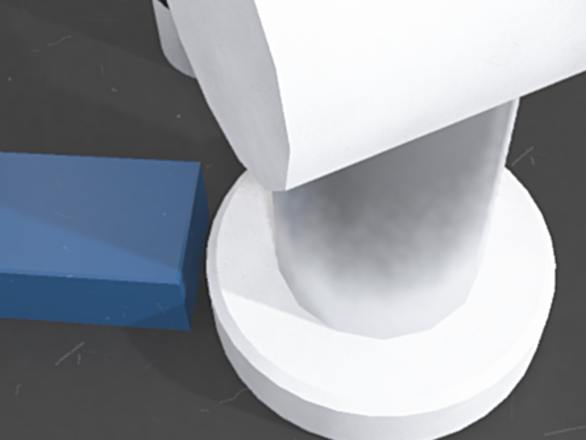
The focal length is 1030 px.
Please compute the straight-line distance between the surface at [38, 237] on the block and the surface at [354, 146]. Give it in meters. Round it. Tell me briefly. Looks like 0.18 m.
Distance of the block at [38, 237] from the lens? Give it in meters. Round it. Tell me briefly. 0.38 m or so.
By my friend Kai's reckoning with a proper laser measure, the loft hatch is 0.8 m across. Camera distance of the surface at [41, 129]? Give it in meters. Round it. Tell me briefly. Around 0.46 m.
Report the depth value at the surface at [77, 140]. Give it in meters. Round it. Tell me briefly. 0.46 m or so.
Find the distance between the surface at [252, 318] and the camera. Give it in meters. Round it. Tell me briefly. The camera is 0.37 m from the surface at [252, 318].
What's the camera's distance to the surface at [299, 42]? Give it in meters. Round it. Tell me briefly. Somewhere near 0.21 m.
